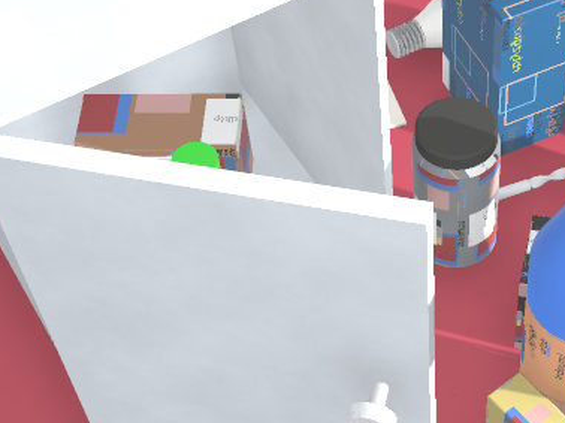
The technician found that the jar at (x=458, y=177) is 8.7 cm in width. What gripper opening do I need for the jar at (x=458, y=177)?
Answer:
You said it's 8.7 cm.
